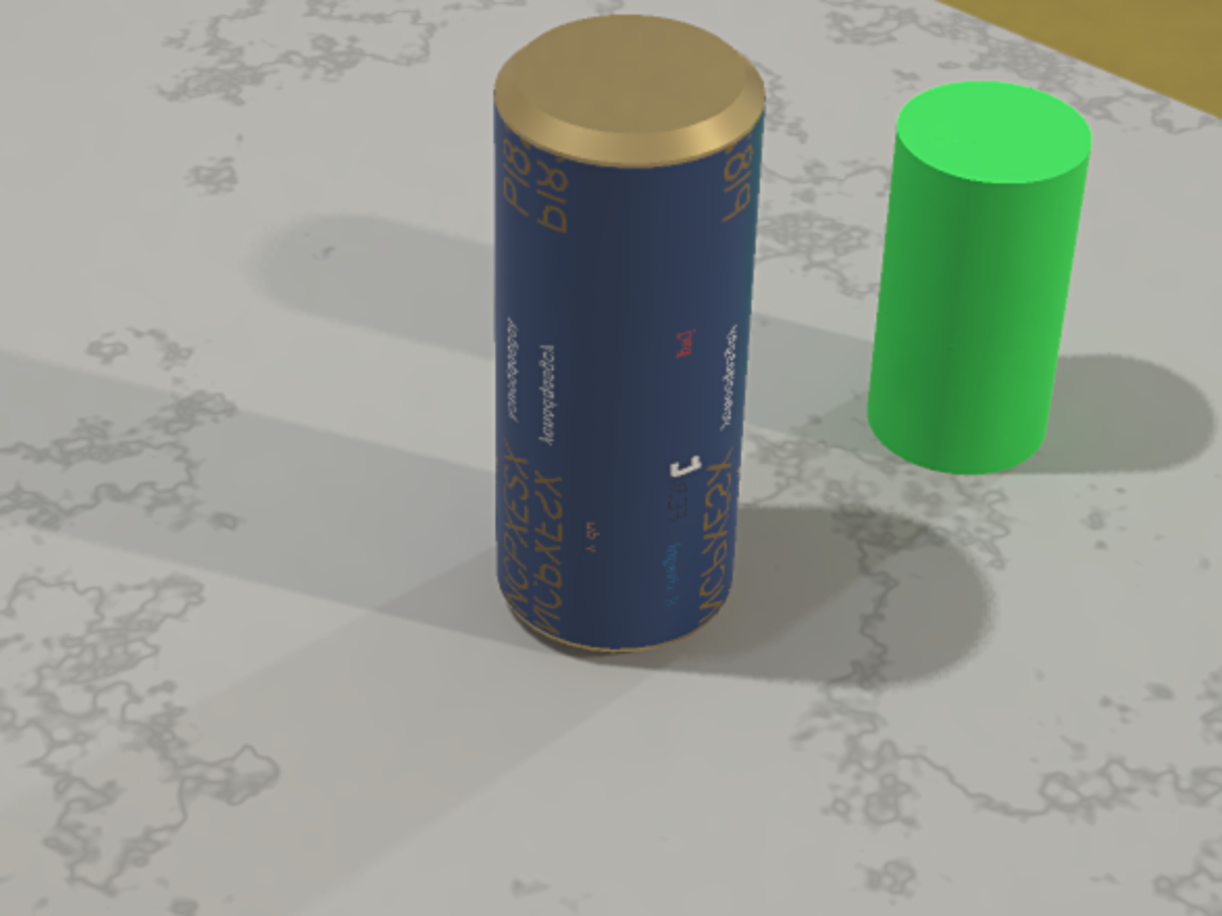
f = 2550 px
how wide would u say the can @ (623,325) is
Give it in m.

Probably around 0.051 m.

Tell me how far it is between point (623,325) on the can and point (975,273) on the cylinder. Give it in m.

Around 0.11 m.

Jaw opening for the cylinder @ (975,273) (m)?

My estimate is 0.042 m.

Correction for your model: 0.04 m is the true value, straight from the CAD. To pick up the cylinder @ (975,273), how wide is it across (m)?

0.04 m wide.

